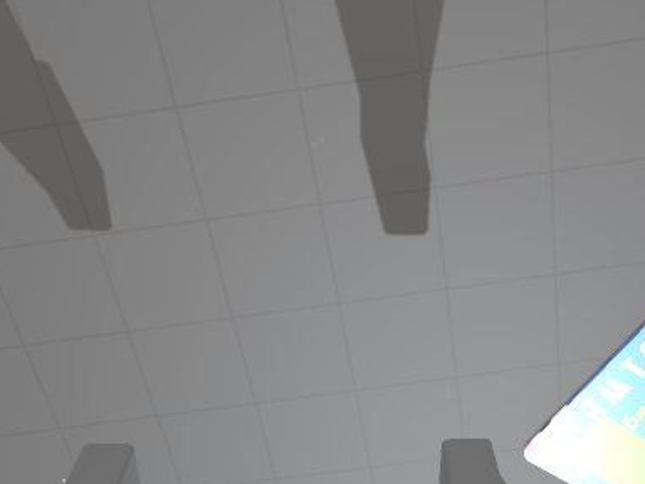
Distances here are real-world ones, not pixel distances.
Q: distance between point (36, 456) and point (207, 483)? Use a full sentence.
Between point (36, 456) and point (207, 483), the distance is 4 centimetres.
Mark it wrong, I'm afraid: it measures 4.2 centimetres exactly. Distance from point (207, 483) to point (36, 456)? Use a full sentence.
Going straight from point (36, 456) to point (207, 483) covers 4.2 centimetres.
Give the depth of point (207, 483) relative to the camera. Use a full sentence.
The camera is separated from point (207, 483) by 18.6 centimetres.
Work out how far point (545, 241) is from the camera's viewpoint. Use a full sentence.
The range from the camera to point (545, 241) is 15.3 centimetres.
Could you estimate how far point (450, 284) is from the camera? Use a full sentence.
The range from the camera to point (450, 284) is 15.9 centimetres.
